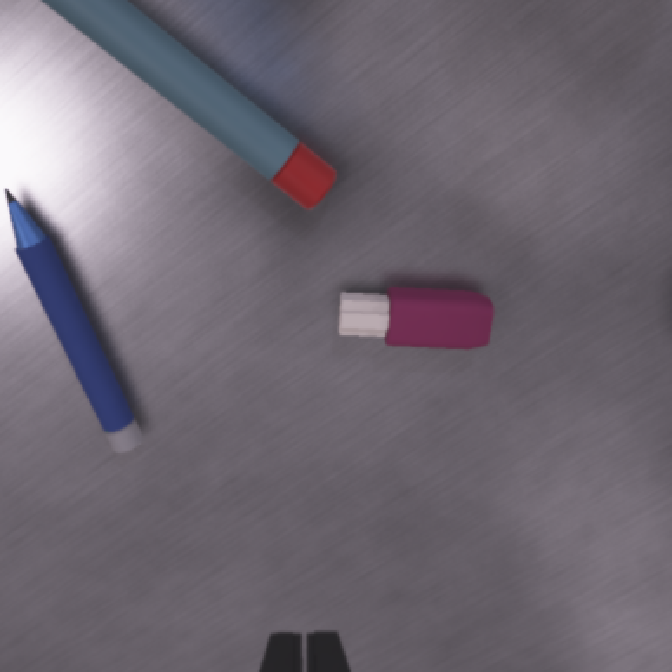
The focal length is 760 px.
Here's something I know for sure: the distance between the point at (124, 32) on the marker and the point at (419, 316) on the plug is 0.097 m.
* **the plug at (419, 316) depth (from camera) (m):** 0.199
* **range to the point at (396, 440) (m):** 0.228
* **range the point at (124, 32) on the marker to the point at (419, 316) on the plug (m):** 0.097
